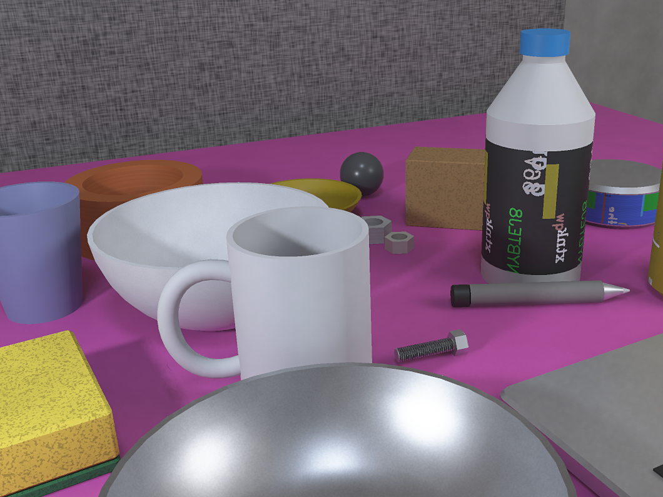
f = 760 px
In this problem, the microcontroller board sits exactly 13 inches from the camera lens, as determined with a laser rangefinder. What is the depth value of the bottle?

18.5 inches

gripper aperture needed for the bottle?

2.6 inches

